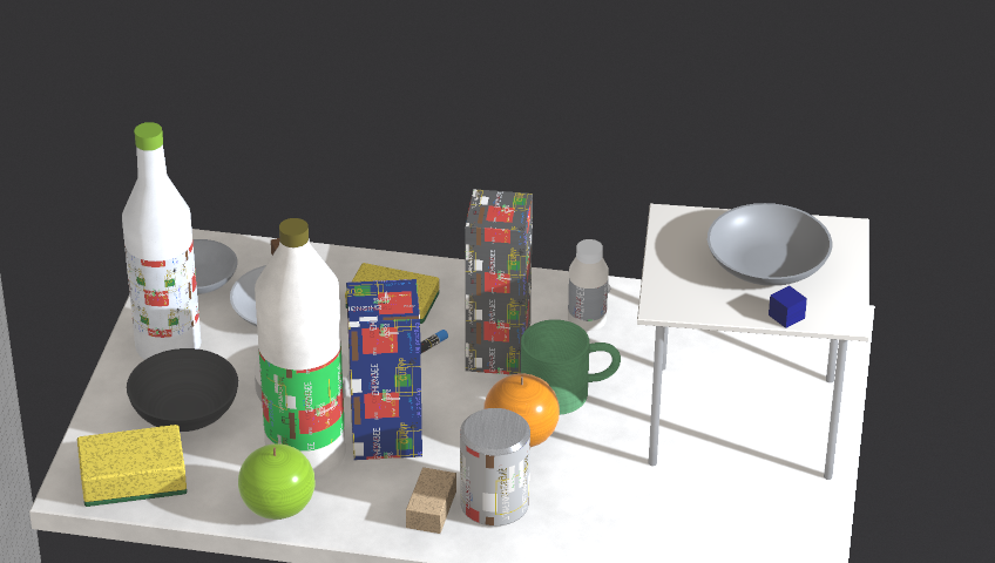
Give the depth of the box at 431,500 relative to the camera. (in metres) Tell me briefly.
Measured from the camera, the box at 431,500 is 2.8 m away.
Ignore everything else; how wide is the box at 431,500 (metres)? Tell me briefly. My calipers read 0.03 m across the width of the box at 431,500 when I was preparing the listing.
The width of the box at 431,500 is 0.03 m.
